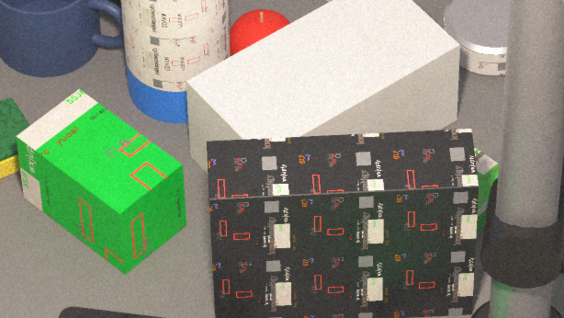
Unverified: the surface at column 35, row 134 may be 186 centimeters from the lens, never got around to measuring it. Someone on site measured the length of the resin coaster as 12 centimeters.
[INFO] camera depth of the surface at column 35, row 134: 239 centimeters.
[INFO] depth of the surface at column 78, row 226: 240 centimeters.
